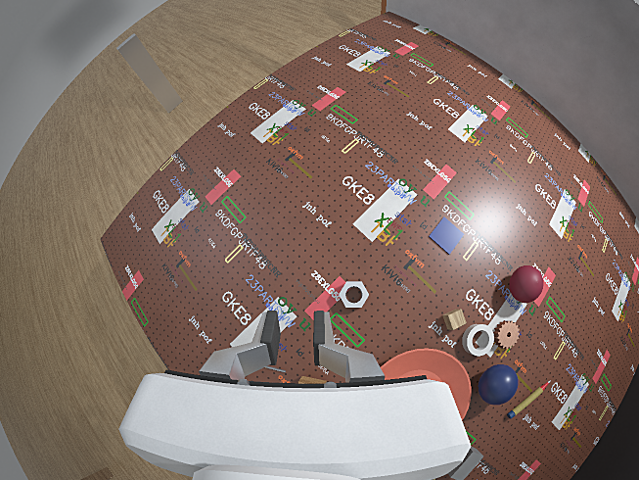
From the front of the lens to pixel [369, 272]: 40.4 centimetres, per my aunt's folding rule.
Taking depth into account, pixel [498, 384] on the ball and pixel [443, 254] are 22.6 centimetres apart.
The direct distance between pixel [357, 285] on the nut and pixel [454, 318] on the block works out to 15.7 centimetres.
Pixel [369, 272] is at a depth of 40.4 centimetres.
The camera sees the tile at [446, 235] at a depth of 40.2 centimetres.
